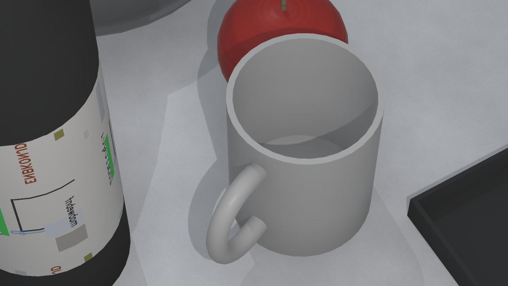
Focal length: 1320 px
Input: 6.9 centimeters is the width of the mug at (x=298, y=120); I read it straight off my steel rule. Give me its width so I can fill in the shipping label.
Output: 6.9 centimeters
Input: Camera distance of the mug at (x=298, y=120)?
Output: 66.8 centimeters
